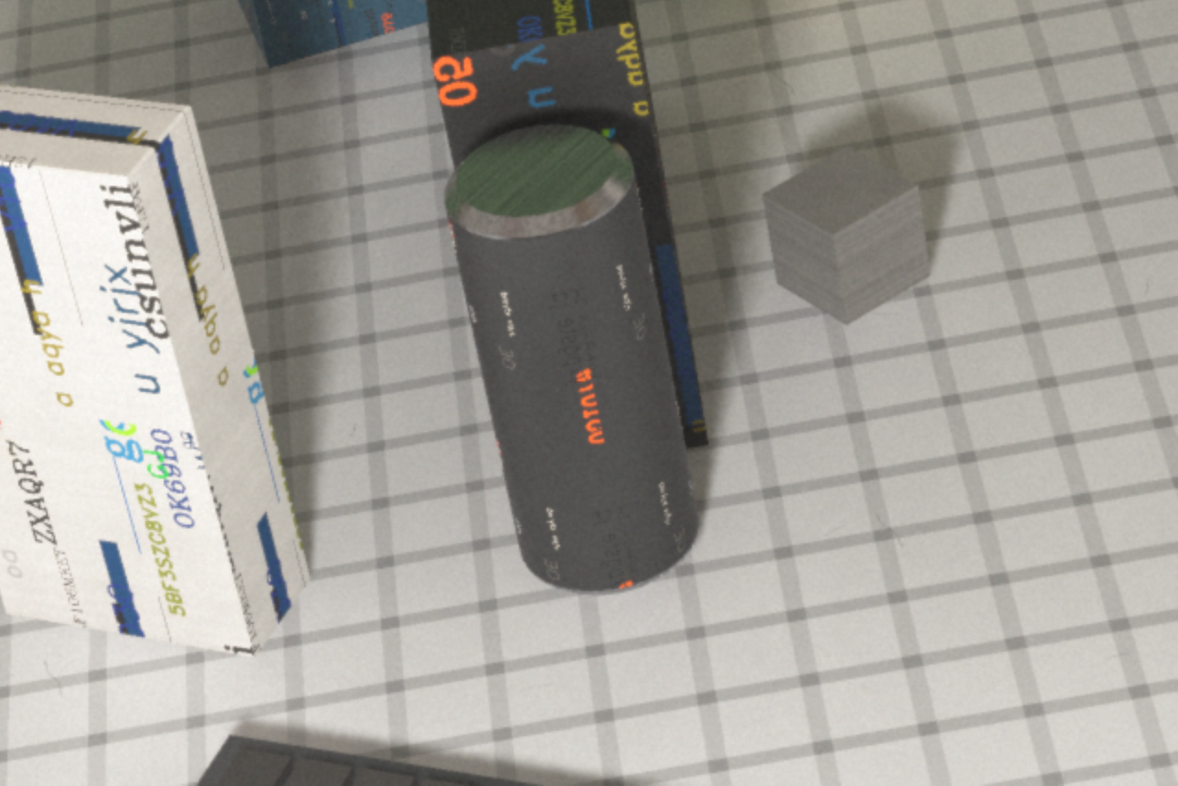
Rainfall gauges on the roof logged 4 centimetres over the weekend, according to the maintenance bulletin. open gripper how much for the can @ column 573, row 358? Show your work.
Distance from the camera ≈ 123.5 cm
Edges: (483, 378), (665, 341)
Size in pixels = √((665 − 483)² + (378 − 341)²) = 186 px
Focal length ≈ 4390 px
Actual size = distance from the camera × size in pixels / focal length = 123.5 × 186 / 4390 = 5.2 cm
